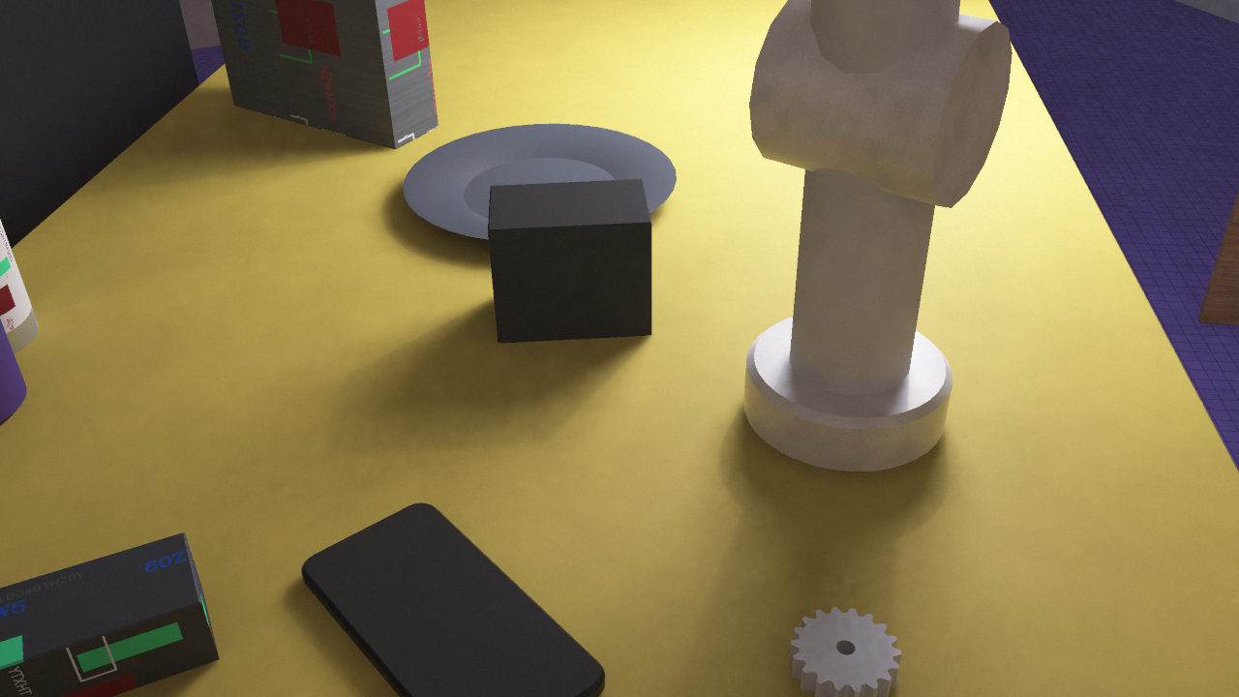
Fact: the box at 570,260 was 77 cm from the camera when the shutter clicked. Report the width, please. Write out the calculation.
Depth = 77.0 cm (from the question)
Edges: (491, 264), (650, 257)
Size in pixels = √((650 - 491)² + (264 - 257)²) = 159 px
Focal length ≈ 1120 px
Actual size = depth × size in pixels / focal length = 77.0 × 159 / 1120 = 10.9 cm
